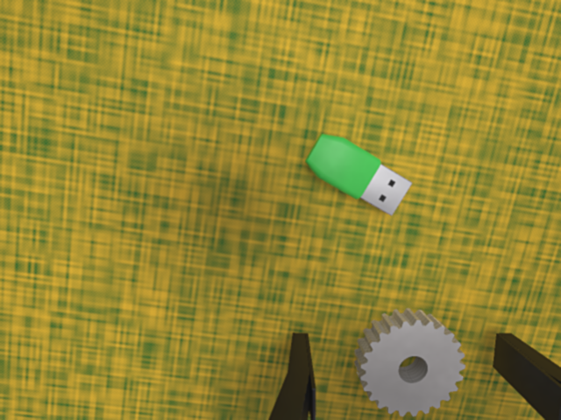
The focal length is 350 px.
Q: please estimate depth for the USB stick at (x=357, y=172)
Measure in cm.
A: I'd say 10.4 centimetres.
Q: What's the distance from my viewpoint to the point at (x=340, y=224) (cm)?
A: Somewhere near 11.4 centimetres.
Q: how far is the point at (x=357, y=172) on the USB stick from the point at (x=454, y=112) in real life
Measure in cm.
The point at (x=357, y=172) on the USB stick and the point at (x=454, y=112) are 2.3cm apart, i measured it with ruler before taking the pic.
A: I'll go with the given 2.3 centimetres.
